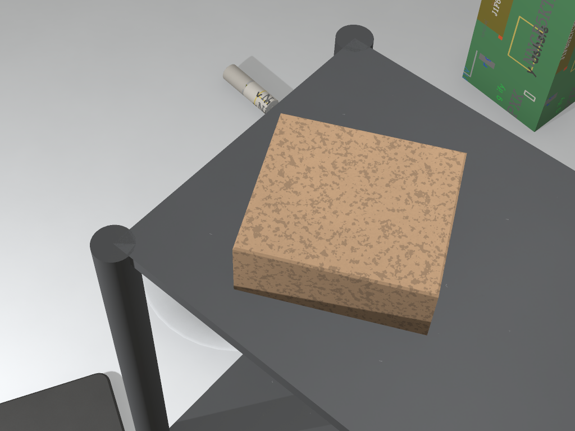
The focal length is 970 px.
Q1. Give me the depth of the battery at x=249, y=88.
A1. 96.1 cm.

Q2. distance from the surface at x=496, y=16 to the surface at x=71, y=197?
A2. 43.3 cm.

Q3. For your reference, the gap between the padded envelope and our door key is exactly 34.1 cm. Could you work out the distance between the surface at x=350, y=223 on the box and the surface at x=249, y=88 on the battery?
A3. 62.3 cm.

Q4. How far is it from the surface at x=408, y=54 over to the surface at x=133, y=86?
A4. 28.9 cm.

